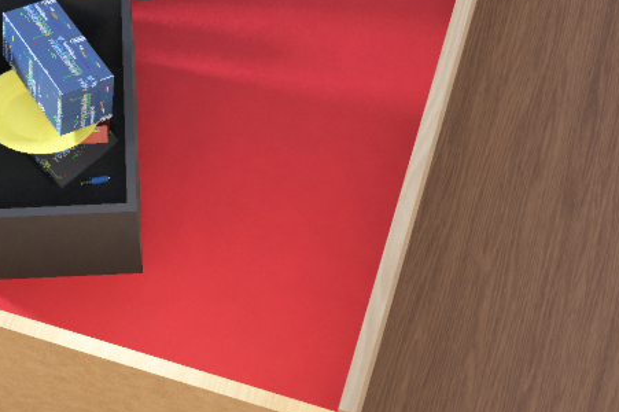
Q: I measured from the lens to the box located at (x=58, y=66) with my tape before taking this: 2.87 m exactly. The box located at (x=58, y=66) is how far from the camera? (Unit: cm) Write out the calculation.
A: Depth = 287.0 cm (as stated)
Answer: 287.0 cm
